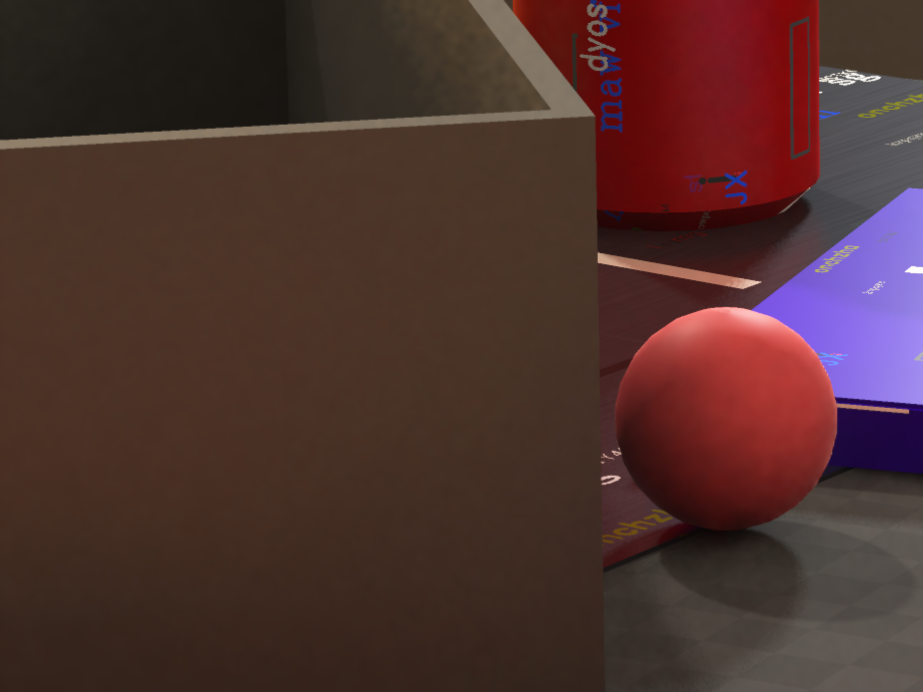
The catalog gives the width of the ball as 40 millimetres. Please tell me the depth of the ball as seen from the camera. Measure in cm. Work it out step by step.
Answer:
Real span = 4.0 cm (as stated)
Opposite edges: (619, 445), (832, 392)
Span in pixels = √((832 − 619)² + (445 − 392)²) = 219 px
Focal length ≈ 5300 px
Depth = focal length × real span / span in pixels = 5300 × 4.0 / 219 = 96.8 cm
